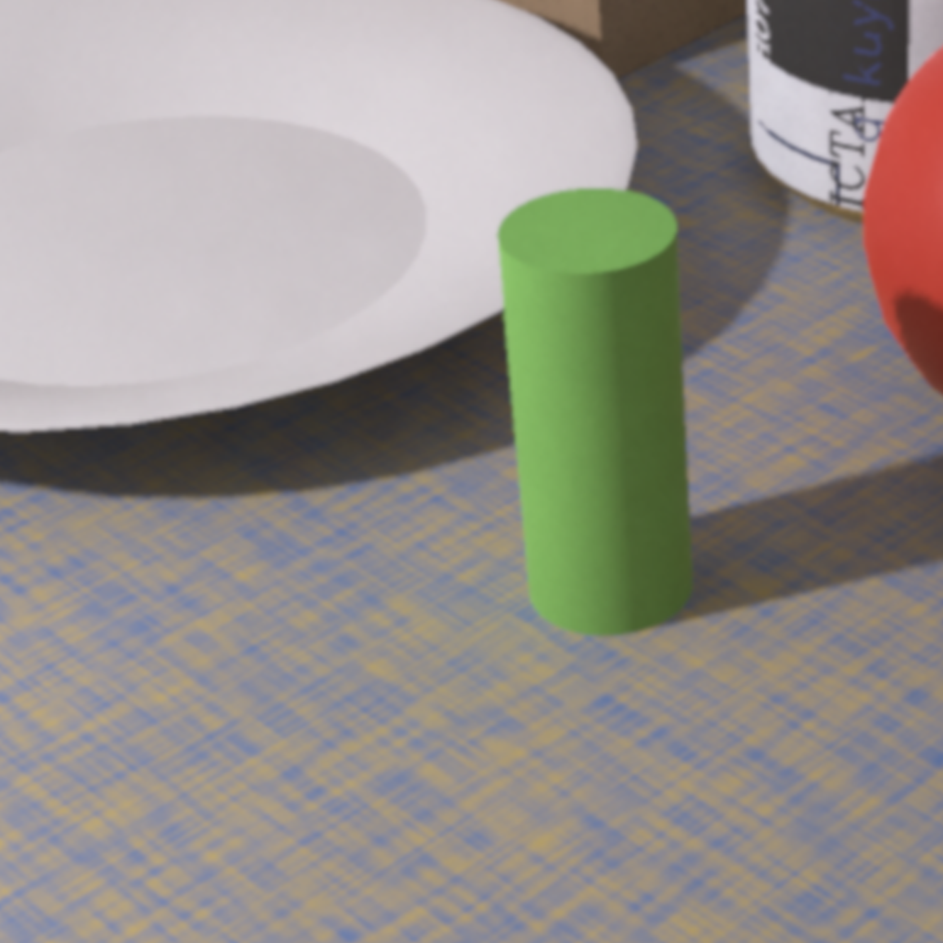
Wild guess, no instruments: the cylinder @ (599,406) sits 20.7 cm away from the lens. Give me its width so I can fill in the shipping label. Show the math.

Depth ~ 34.6 cm
Edge pixels: (514, 415), (682, 407)
Size in the image = sqrt((682 - 514)**2 + (415 - 407)**2) = 168 px
Focal length ~ 2650 px
Physical size = depth * size in the image / focal length = 34.6 * 168 / 2650 = 2.2 cm
